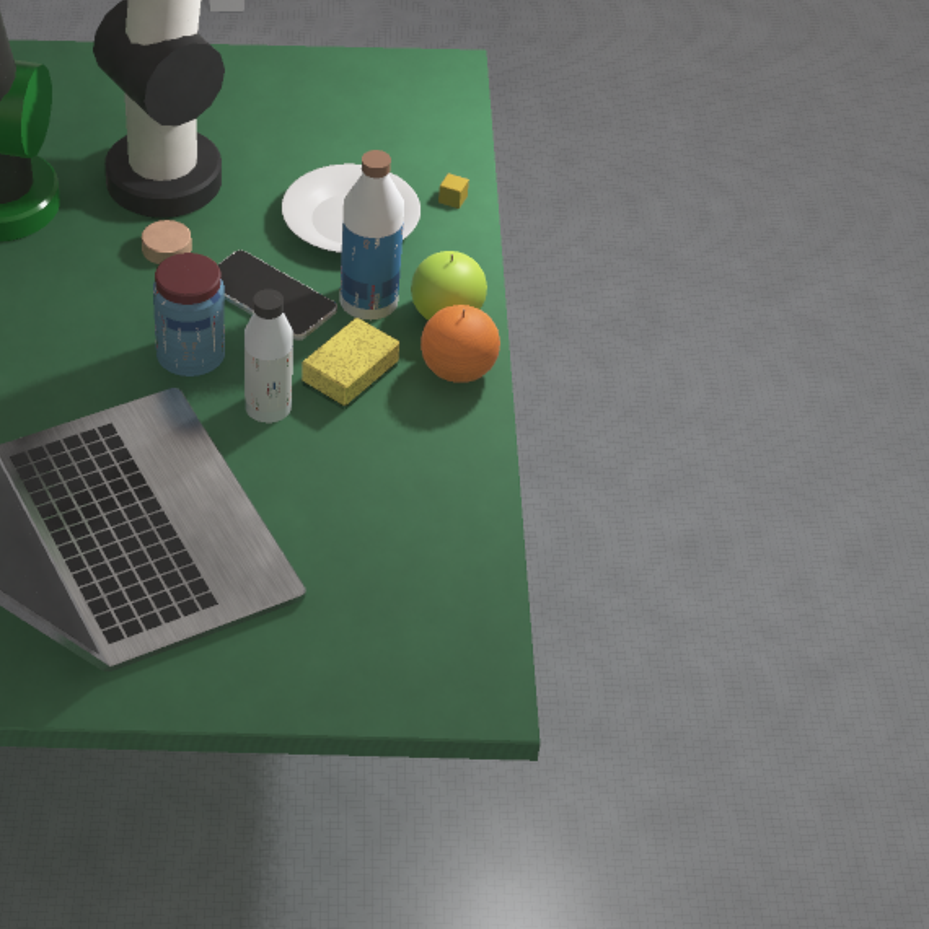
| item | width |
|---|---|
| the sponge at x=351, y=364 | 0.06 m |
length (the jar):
0.12 m.
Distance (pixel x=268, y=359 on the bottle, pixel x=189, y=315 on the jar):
0.09 m.
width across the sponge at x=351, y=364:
0.06 m.
